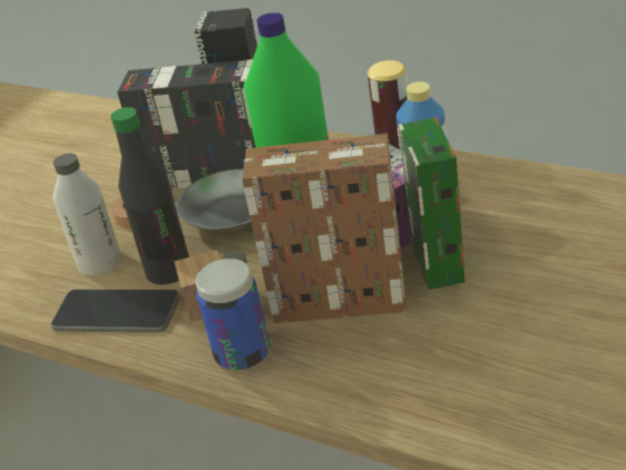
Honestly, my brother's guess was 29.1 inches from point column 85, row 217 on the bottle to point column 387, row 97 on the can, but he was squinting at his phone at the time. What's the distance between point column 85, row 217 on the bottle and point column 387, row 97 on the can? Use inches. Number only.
16.9
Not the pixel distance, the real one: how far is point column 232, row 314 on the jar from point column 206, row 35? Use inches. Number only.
18.4
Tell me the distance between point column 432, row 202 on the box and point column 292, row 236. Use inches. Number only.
6.3
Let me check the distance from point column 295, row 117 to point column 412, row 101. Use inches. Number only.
9.3
